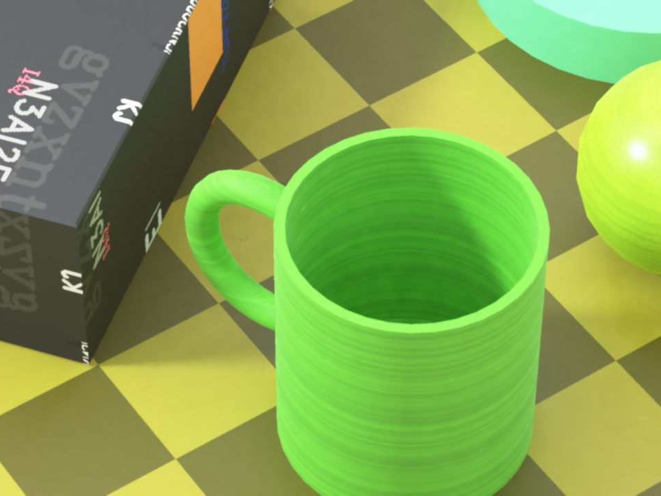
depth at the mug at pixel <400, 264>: 905 millimetres
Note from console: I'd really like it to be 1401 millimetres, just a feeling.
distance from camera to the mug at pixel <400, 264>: 905 millimetres
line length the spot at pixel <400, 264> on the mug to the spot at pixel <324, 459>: 69 millimetres
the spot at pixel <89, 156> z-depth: 886 millimetres
